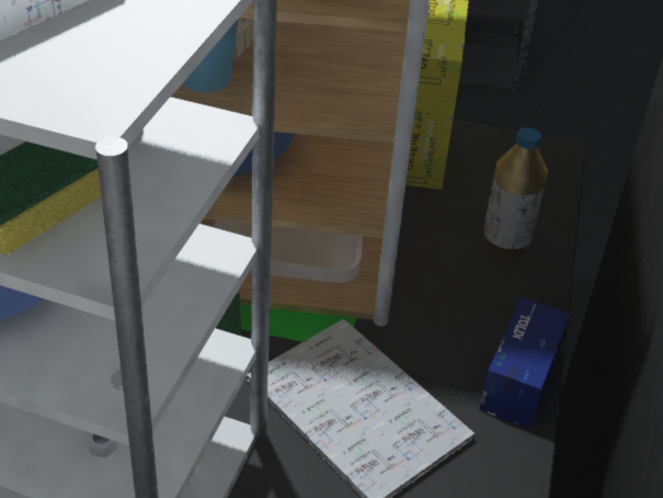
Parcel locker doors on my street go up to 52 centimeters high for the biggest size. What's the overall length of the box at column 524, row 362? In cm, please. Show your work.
Depth ≈ 119.5 cm
Edges: (502, 418), (545, 305)
Size in pixels = √((545 - 502)² + (418 - 305)²) = 121 px
Focal length ≈ 1020 px
Actual size = depth × size in pixels / focal length = 119.5 × 121 / 1020 = 14.2 cm
